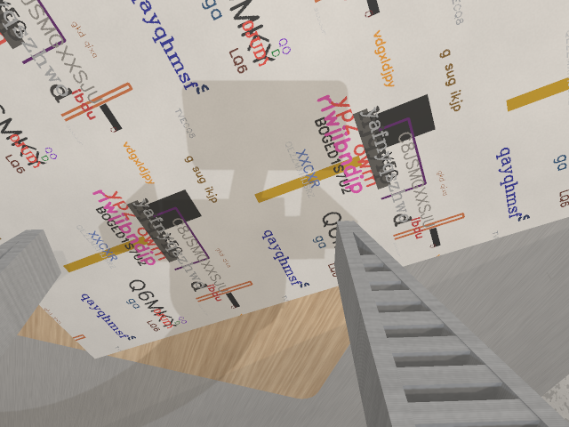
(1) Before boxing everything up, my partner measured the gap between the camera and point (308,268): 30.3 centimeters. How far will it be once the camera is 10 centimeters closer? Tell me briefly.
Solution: That would be 20.3 centimeters.
